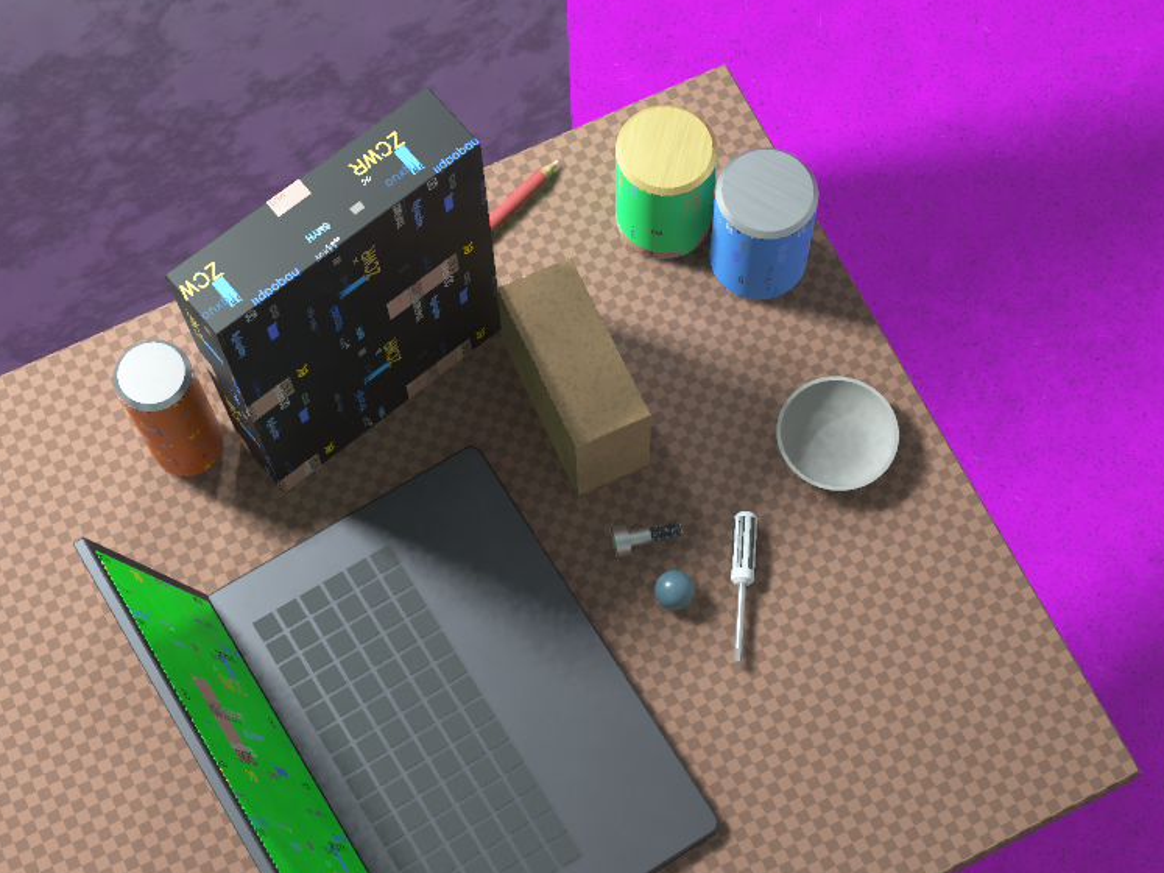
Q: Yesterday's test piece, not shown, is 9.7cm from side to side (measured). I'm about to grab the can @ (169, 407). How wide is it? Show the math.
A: Distance ≈ 144.8 cm
Opposite edges: (136, 424), (203, 391)
Size in the image = √((203 - 136)² + (424 - 391)²) = 75 px
Focal length ≈ 2120 px
Physical size = distance · size in the image / focal length = 144.8 · 75 / 2120 = 5.1 cm
